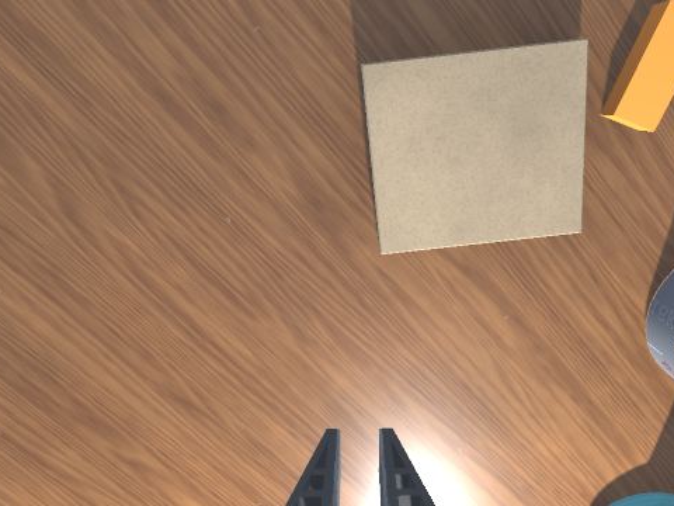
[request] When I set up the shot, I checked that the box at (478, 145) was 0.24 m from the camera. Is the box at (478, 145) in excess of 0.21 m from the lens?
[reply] Yes
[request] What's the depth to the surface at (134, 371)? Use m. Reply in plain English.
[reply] That's 0.316 m.
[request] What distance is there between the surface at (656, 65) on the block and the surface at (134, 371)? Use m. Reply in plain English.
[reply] 0.358 m
